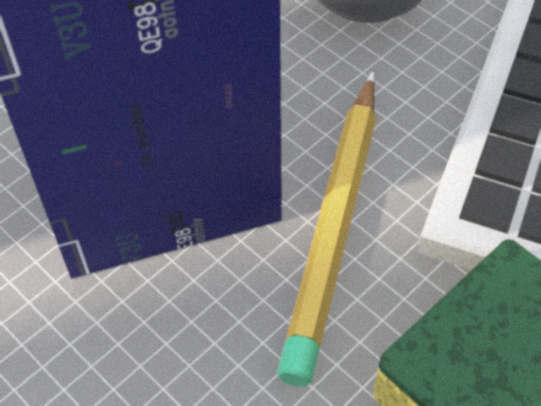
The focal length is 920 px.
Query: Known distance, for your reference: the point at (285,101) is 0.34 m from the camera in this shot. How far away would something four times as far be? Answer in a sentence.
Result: That would be 1.36 m.
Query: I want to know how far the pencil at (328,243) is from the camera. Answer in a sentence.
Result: The z-distance from the camera to the pencil at (328,243) is 0.293 m.
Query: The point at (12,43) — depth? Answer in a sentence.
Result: The distance from the camera to the point at (12,43) is 0.212 m.
